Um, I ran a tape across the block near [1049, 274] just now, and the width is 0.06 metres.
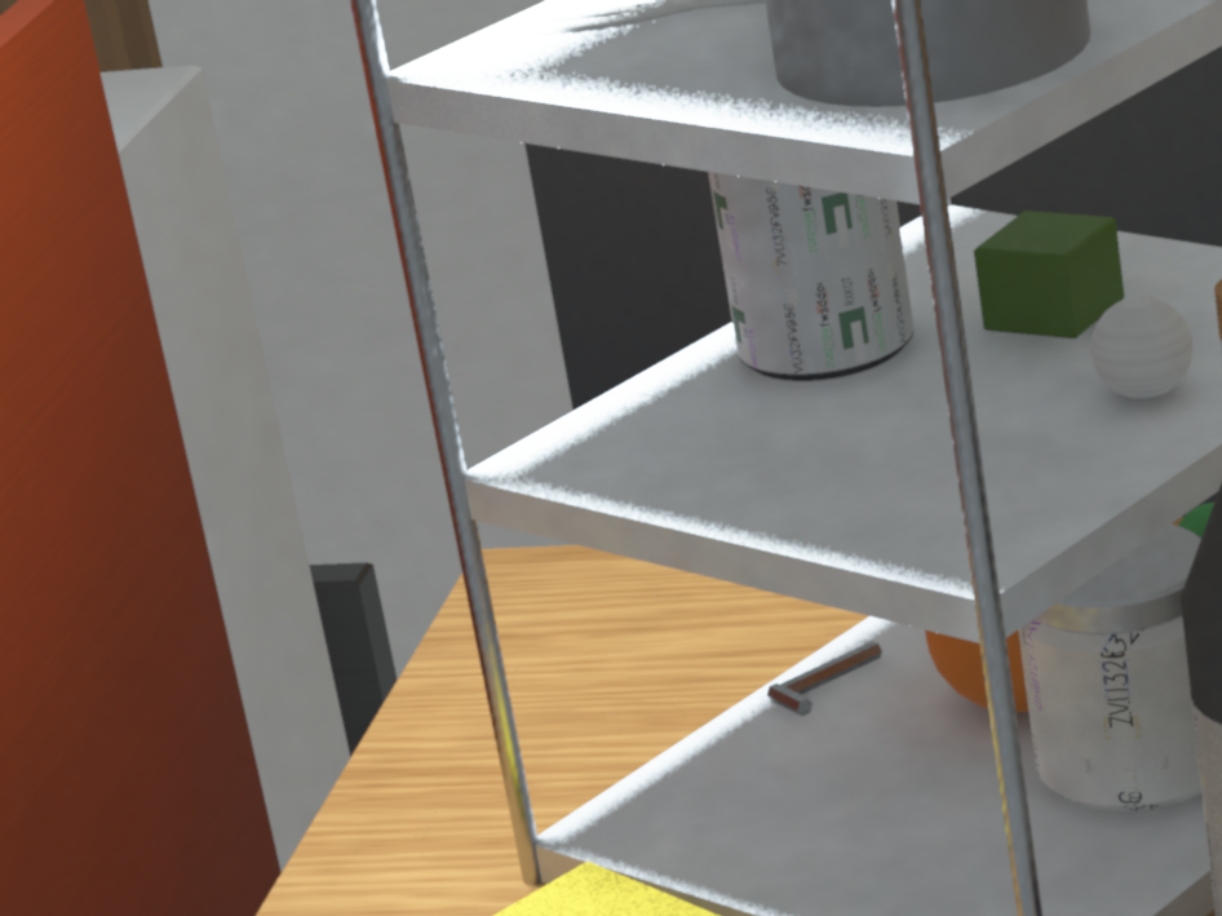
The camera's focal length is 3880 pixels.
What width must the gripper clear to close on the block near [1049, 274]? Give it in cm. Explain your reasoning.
Real span = 6.0 cm (from the question)
There's nothing to calculate: the width is 6.0 cm.
